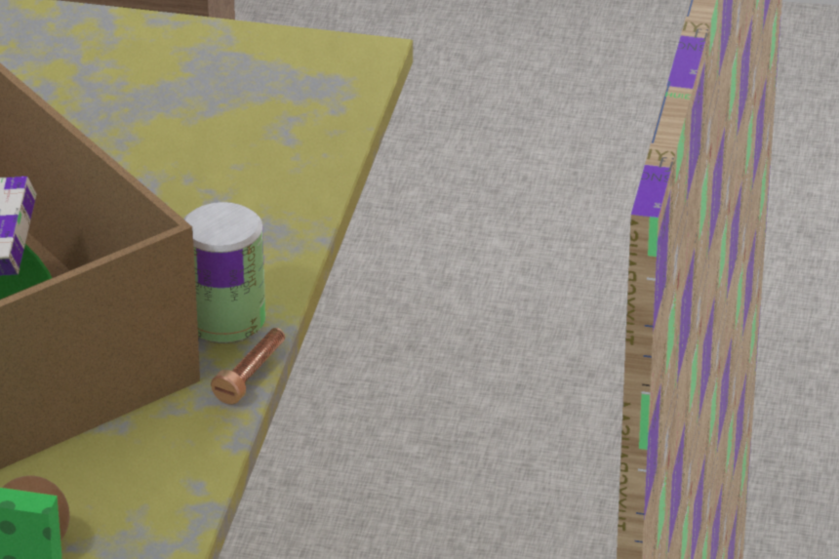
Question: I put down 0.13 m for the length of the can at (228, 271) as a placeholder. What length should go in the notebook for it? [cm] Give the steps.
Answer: Depth ≈ 305.6 cm
Edge pixels: (220, 203), (237, 340)
Span in pixels = √((237 - 220)² + (340 - 203)²) = 138 px
Focal length ≈ 3390 px
Actual span = depth × span in pixels / focal length = 305.6 × 138 / 3390 = 12.4 cm
